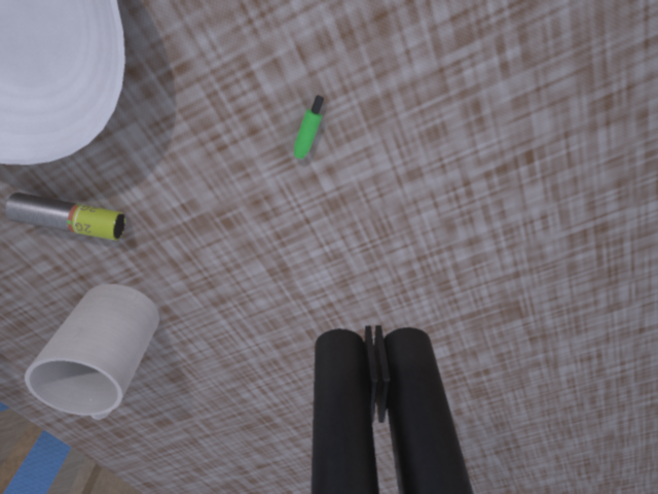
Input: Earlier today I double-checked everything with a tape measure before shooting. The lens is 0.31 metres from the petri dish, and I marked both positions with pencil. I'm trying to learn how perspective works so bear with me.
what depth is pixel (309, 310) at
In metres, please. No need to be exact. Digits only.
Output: 0.35
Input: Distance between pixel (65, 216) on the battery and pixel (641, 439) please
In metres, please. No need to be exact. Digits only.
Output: 0.66
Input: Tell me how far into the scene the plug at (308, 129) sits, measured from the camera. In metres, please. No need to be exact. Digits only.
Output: 0.25
